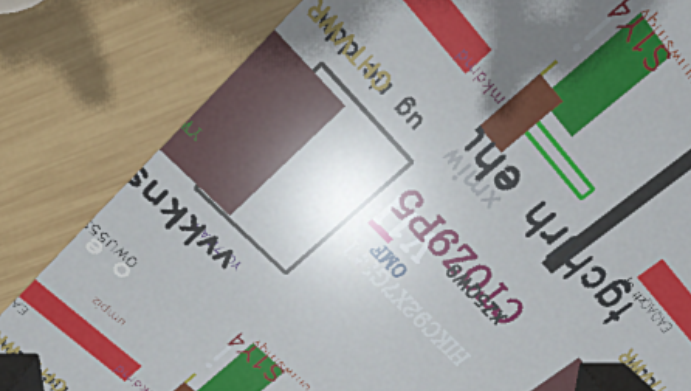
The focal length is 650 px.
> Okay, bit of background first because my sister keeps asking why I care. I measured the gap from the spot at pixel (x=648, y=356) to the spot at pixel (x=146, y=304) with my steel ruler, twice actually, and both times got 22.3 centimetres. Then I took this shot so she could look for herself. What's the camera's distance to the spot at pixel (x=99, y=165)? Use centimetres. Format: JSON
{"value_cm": 25.7}
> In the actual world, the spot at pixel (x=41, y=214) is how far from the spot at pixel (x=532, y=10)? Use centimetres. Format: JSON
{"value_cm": 20.7}
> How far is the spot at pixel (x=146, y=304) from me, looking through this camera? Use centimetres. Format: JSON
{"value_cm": 27.6}
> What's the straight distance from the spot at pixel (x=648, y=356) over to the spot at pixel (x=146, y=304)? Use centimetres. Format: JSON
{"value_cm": 22.3}
